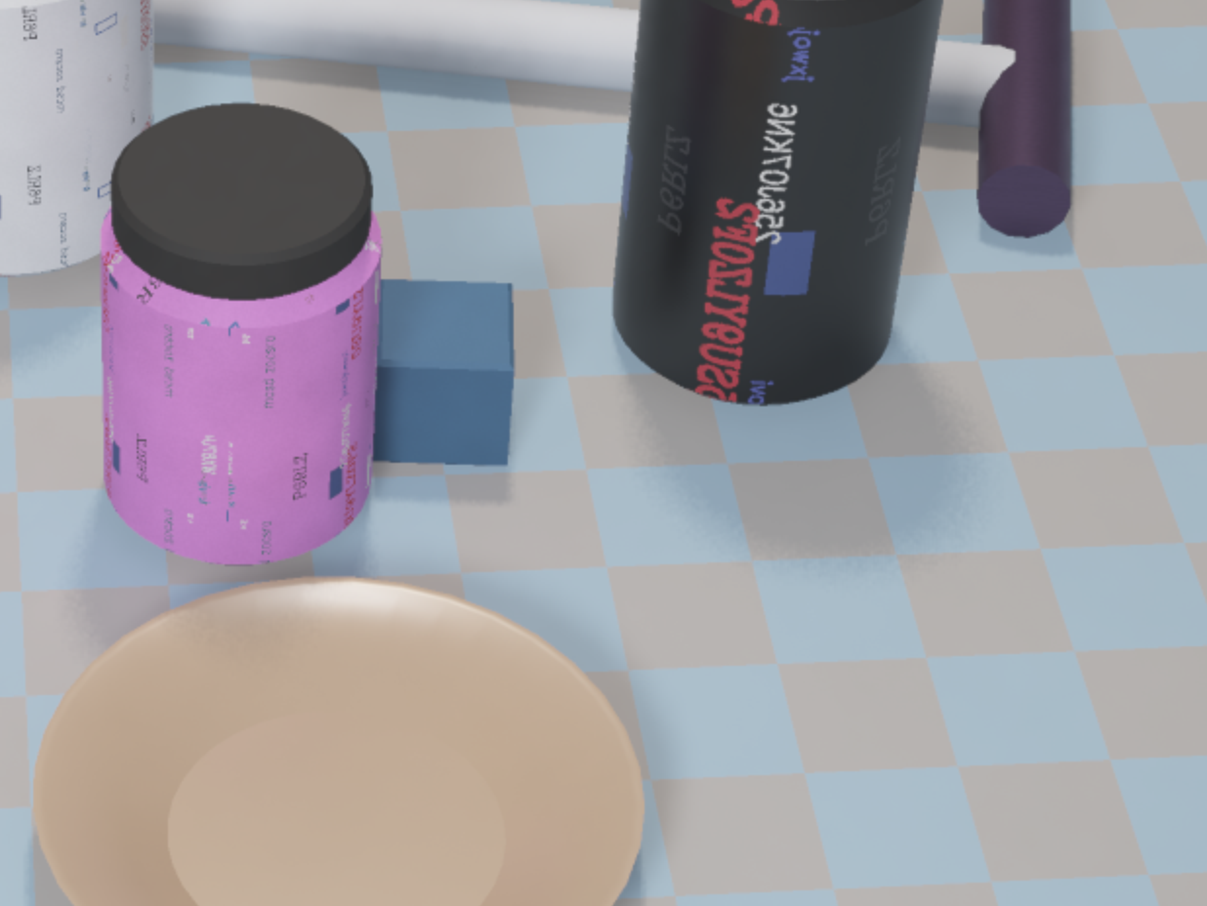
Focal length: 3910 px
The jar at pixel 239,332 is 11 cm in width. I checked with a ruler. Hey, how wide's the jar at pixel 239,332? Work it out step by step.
True size ≈ 11.0 cm (your figure)
No estimate is needed, so the answer is 11.0 cm.
